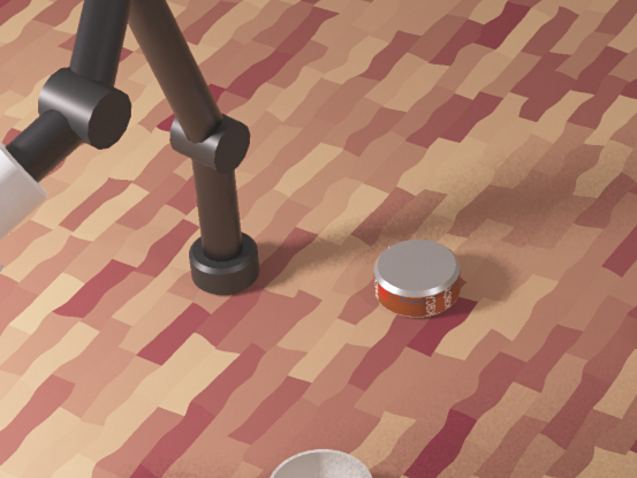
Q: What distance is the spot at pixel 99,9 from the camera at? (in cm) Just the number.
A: 187
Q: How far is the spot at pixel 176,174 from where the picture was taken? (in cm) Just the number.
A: 238
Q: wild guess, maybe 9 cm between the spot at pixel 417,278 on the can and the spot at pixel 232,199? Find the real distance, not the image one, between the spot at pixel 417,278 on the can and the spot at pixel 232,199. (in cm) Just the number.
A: 20
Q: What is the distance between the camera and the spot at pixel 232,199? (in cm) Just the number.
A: 217
